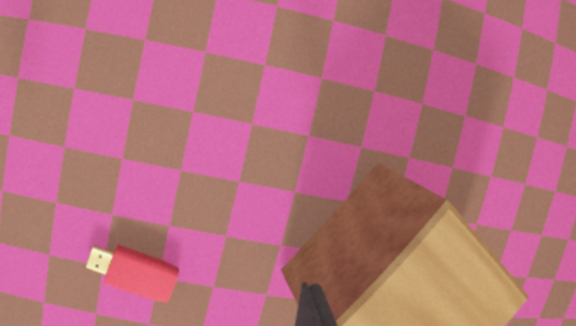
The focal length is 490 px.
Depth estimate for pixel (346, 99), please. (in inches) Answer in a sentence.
It's 6in away.

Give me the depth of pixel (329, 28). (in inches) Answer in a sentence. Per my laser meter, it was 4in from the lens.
The depth is 4in.

